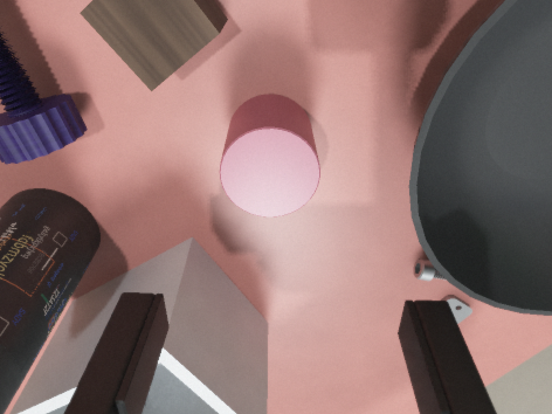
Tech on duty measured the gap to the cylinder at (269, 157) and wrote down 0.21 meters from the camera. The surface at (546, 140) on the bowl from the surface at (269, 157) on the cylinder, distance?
0.176 meters.
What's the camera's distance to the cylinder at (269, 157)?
0.21 meters.
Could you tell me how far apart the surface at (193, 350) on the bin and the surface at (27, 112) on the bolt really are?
0.155 meters.
